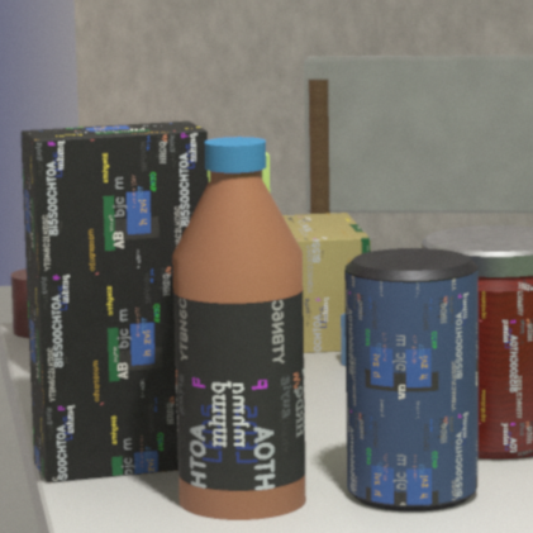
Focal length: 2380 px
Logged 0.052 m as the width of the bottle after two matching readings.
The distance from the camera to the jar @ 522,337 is 1.031 m.
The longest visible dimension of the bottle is 0.155 m.
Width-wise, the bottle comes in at 0.052 m.
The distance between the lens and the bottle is 0.954 m.
